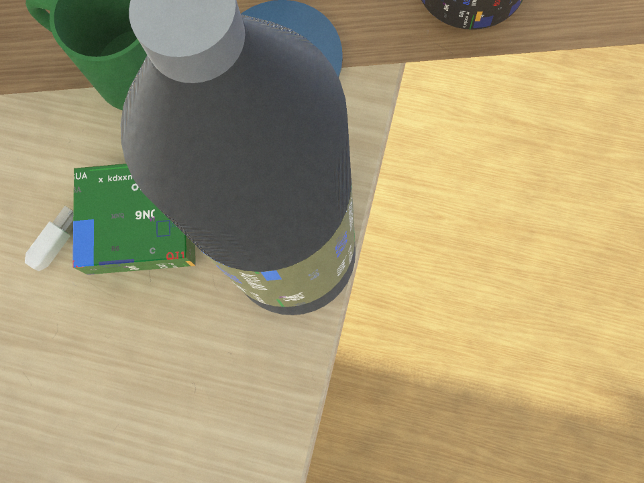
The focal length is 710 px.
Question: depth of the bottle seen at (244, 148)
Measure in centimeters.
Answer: 23.6

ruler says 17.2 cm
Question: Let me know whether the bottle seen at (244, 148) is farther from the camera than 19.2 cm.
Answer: Nope.

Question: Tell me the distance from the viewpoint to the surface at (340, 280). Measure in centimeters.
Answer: 33

